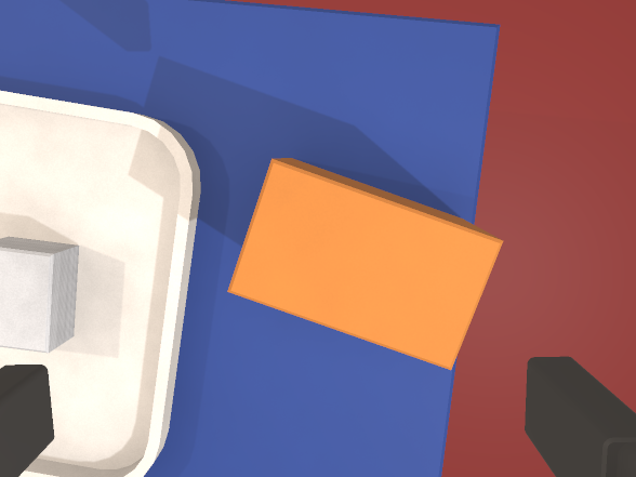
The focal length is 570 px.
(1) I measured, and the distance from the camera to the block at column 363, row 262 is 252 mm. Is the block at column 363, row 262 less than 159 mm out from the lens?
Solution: No
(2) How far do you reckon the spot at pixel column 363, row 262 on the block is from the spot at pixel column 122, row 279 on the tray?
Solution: Measured in 3D, the distance from the spot at pixel column 363, row 262 on the block to the spot at pixel column 122, row 279 on the tray is 170 mm.
